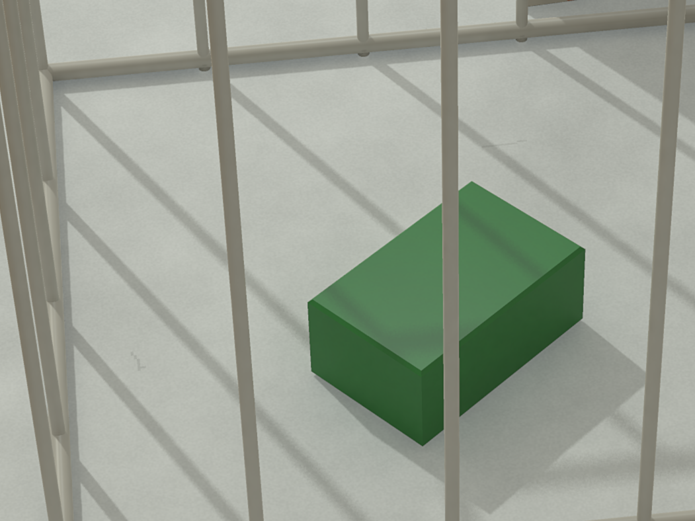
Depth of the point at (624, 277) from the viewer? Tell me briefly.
The depth at the point at (624, 277) is 724 millimeters.

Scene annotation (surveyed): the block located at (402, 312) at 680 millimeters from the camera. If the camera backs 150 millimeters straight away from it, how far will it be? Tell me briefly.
It works out to 830 millimeters.

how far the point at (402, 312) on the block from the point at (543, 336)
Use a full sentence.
Taking depth into account, the point at (402, 312) on the block and the point at (543, 336) are 42 millimeters apart.

